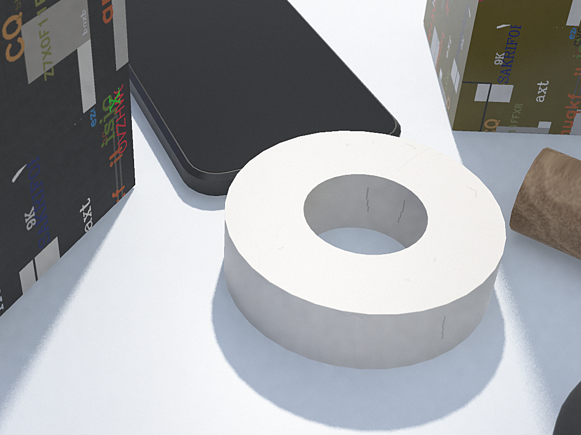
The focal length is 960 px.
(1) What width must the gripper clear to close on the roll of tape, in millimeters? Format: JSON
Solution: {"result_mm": 68}
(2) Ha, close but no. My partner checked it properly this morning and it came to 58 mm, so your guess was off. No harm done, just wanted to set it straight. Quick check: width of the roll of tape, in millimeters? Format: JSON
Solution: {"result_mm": 58}
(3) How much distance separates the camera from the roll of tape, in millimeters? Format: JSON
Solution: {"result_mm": 191}
